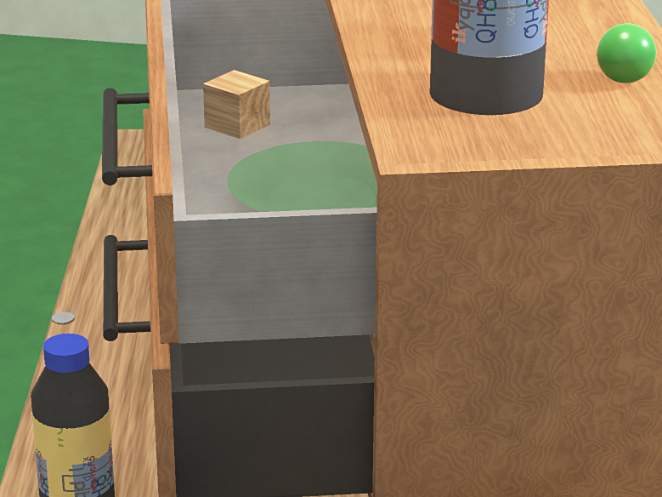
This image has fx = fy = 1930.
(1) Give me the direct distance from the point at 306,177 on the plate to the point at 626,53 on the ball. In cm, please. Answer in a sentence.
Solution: The point at 306,177 on the plate and the point at 626,53 on the ball are 28 cm apart.
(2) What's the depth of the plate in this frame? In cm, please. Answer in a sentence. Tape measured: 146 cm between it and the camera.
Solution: In camera coordinates, the plate has a depth of 146 cm.
